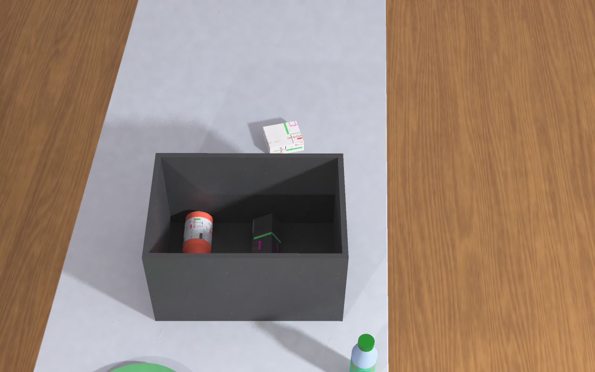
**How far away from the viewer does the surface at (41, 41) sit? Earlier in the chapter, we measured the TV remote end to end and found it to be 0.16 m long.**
3.53 m

